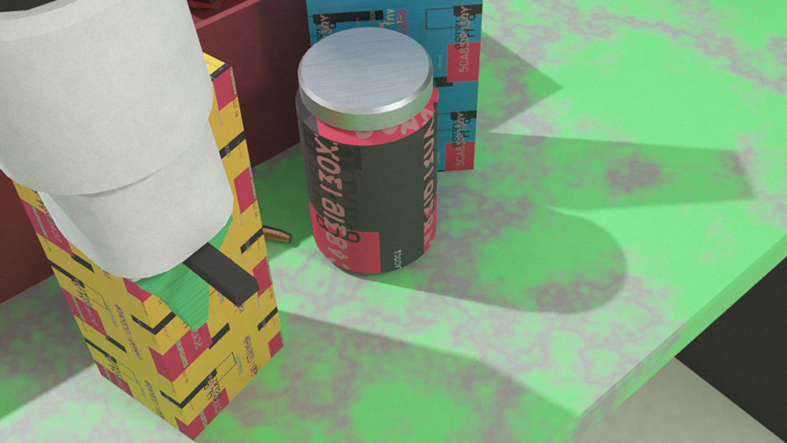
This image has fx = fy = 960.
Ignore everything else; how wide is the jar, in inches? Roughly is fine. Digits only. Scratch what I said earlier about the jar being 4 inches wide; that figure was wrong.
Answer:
3
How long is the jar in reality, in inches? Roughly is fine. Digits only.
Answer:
6
